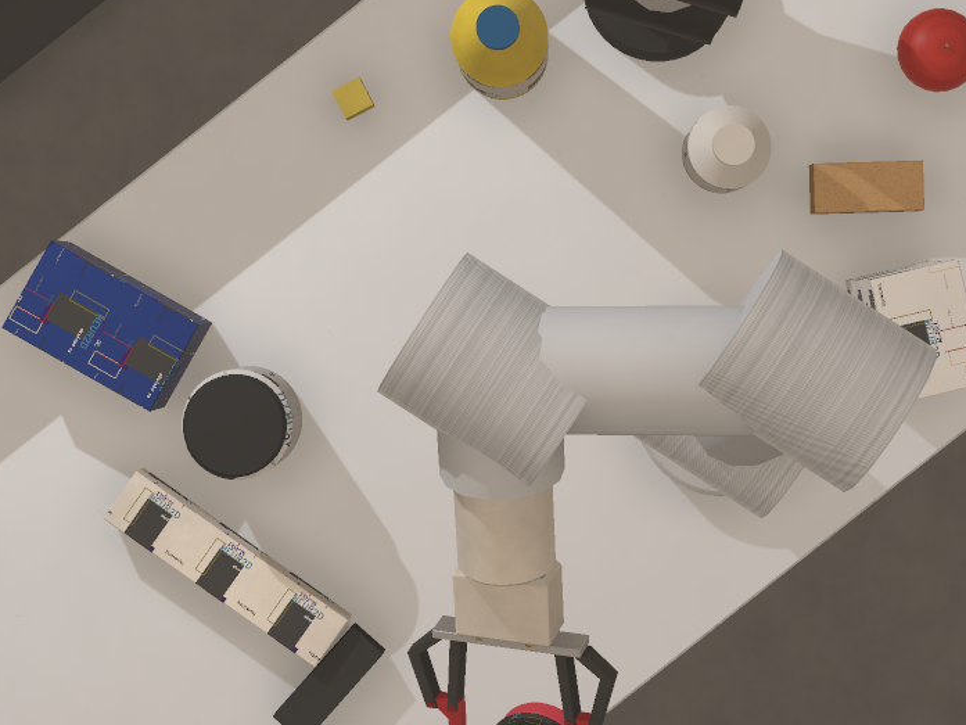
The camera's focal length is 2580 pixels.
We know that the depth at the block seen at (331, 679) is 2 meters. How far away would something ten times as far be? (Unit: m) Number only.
20

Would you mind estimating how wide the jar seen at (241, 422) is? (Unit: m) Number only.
0.1

